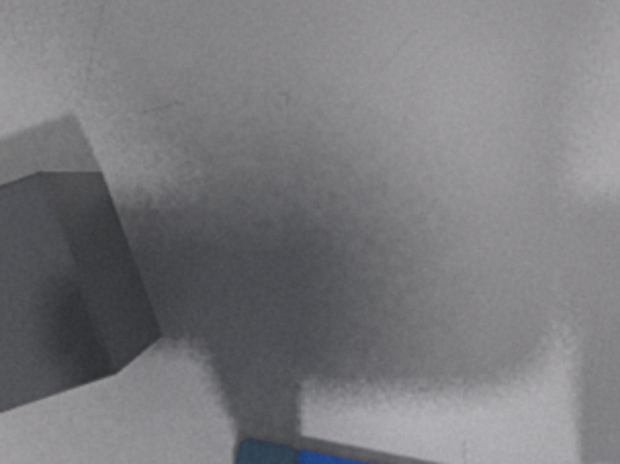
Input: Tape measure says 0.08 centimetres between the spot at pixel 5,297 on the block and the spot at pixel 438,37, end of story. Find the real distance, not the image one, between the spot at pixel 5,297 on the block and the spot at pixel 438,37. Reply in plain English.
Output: That 0.08 centimetres doesn't fit this picture. I'd estimate 8 centimetres.
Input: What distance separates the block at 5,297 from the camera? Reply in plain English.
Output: It's 12 centimetres away.
